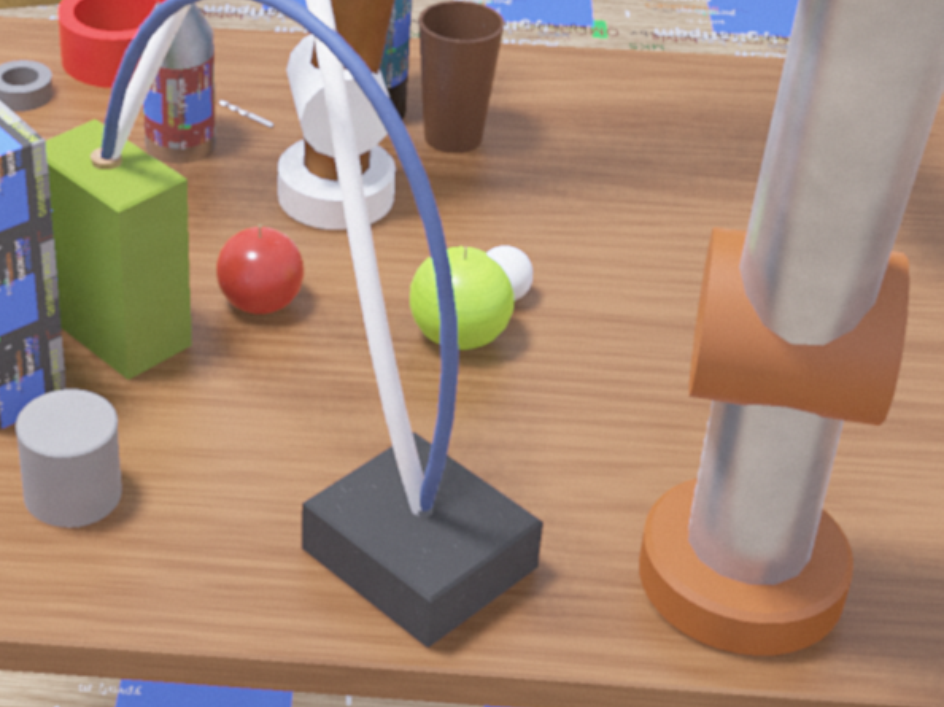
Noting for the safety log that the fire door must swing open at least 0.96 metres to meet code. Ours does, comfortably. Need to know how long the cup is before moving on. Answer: Approximately 0.12 metres.
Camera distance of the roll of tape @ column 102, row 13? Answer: Approximately 1.62 metres.
